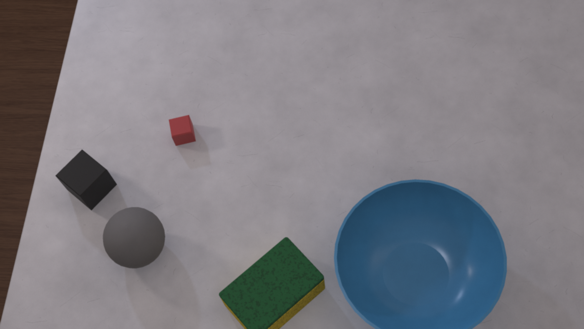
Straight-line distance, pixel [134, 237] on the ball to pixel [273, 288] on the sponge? ~15.6 cm
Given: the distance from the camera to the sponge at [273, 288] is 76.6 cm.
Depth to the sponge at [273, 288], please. 76.6 cm
